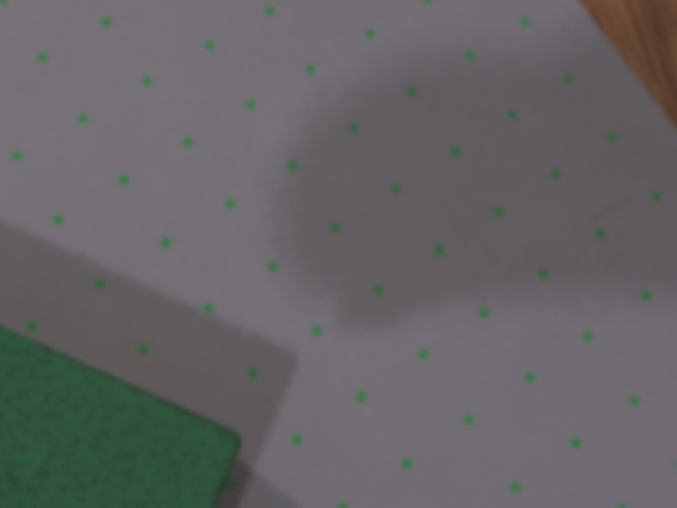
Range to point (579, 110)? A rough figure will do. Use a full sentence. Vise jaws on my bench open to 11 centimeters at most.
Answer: Seen from the camera, point (579, 110) lies at a depth of 30 centimeters.
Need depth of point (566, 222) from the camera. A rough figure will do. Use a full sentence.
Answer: Along the camera's viewing axis, point (566, 222) is 29 centimeters out.
